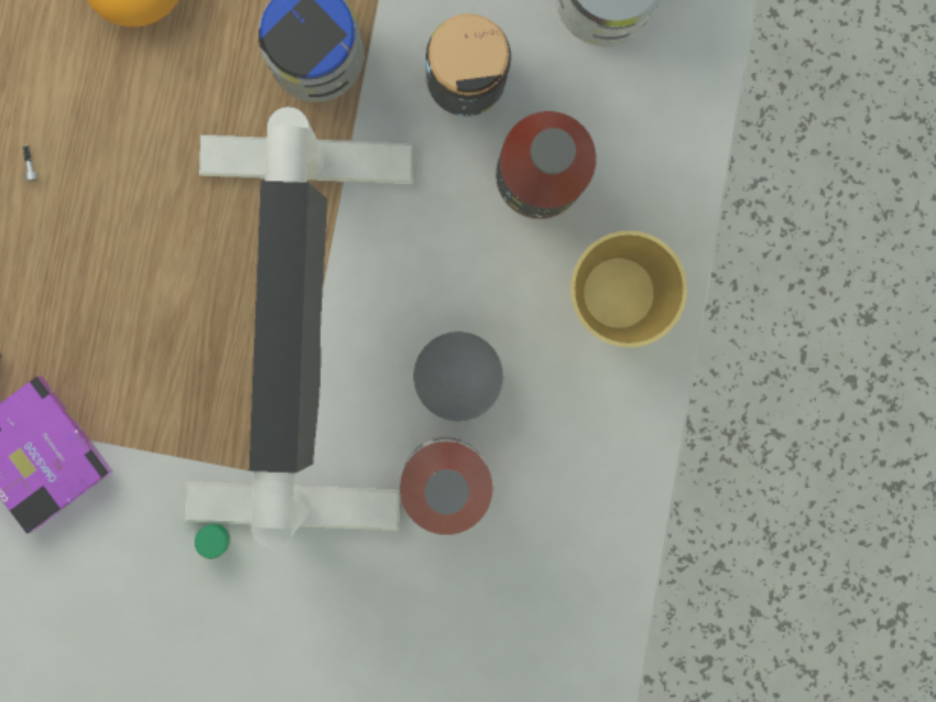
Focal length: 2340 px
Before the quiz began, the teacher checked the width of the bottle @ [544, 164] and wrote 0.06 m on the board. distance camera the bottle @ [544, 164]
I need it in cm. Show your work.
Physical span ≈ 6.0 cm (your figure)
Edge pixels: (504, 144), (586, 186)
Span in pixels = sqrt((586 - 504)^2 + (186 - 144)^2) = 92 px
Distance = focal length * physical span / span in pixels = 2340 * 6.0 / 92 = 152.6 cm
